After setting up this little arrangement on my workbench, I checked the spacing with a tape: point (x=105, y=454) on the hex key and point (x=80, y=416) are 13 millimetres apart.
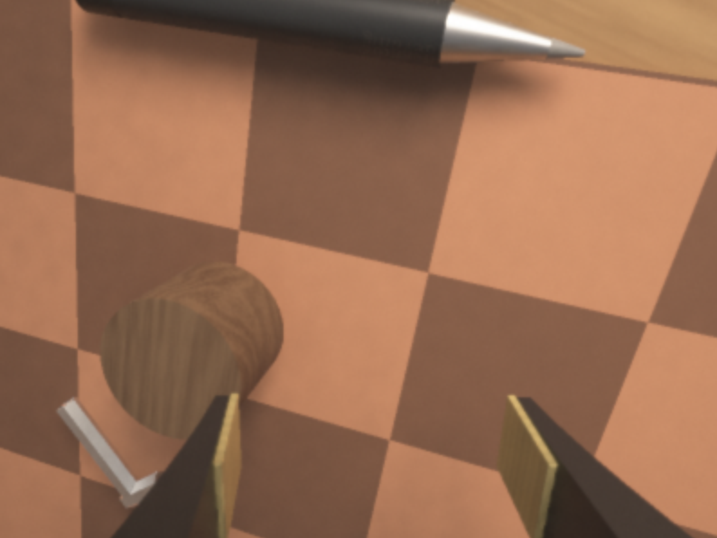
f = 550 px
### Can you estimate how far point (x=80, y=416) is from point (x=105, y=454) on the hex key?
13 millimetres

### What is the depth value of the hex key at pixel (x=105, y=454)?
151 millimetres

